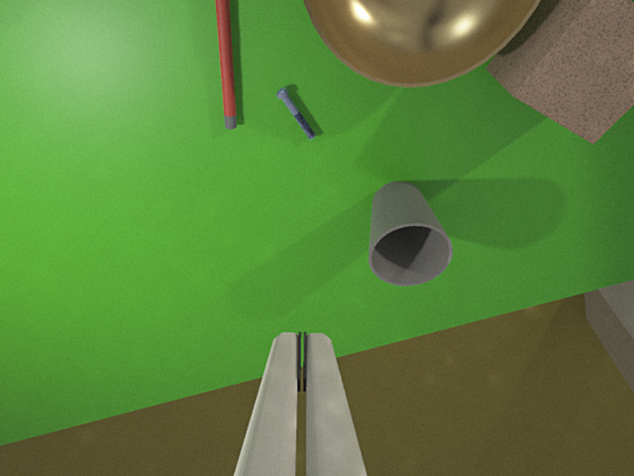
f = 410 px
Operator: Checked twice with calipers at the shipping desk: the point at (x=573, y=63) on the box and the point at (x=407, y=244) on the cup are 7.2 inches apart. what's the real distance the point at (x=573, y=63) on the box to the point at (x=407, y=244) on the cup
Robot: 7.2 inches
